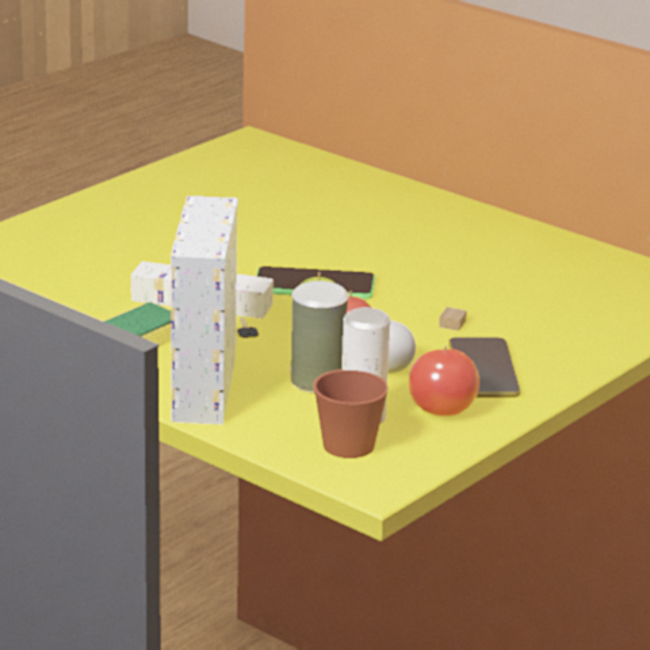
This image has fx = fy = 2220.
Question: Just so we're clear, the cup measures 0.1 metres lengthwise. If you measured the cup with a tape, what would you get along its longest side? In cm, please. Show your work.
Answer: Actual span = 10.0 cm (given)
There's nothing to calculate: the length is 10.0 cm.
